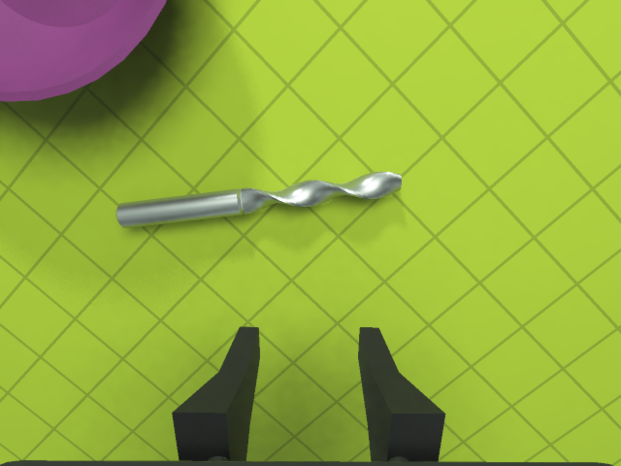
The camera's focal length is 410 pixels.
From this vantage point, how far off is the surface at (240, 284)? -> I'd estimate 7.3 inches.
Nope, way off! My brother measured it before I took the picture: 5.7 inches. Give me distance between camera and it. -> 5.7 inches from the camera.
